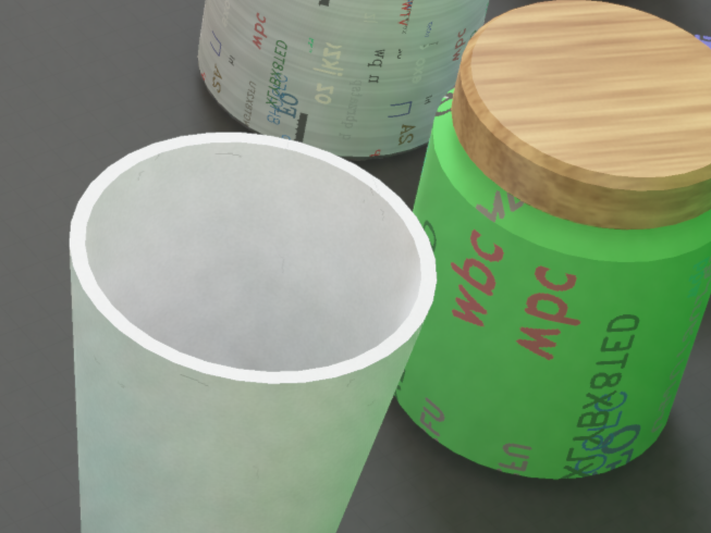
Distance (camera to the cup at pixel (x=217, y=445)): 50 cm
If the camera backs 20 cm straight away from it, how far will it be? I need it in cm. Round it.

70

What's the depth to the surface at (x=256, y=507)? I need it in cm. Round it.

52

